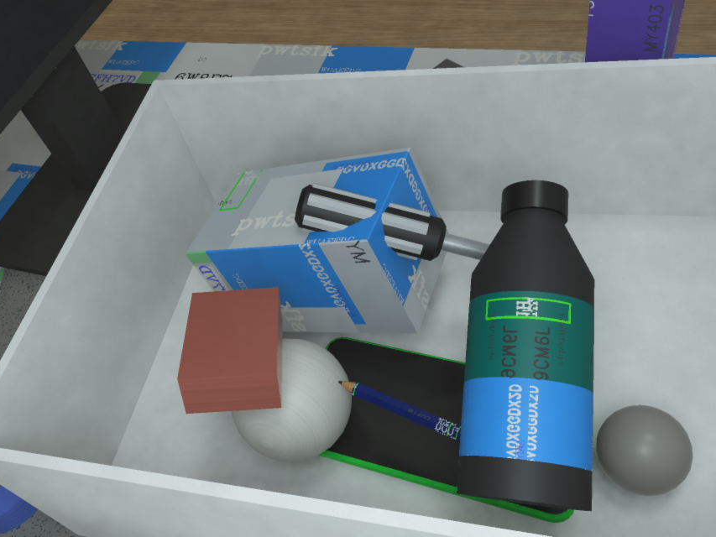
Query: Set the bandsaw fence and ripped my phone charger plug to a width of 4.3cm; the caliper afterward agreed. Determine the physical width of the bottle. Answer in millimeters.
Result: 51
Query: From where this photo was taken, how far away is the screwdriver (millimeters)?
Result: 361
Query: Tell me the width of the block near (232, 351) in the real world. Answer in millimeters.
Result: 47
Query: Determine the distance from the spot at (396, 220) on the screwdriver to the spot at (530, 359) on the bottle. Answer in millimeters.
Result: 109
